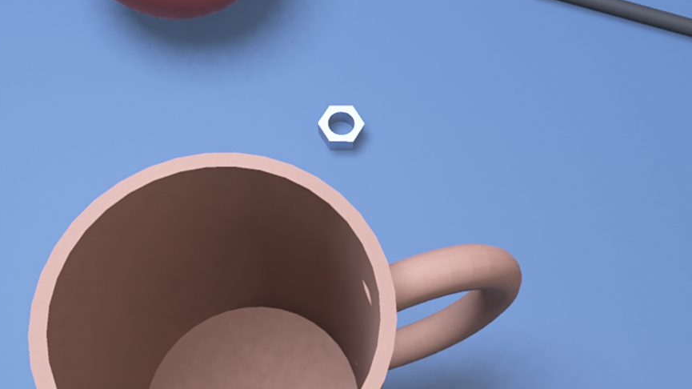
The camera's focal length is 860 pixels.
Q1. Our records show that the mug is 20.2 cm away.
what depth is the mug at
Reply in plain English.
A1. Depth: 20.2 cm.

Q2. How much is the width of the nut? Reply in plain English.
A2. 1.2 cm

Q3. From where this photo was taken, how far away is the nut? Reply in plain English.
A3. 22.9 cm.

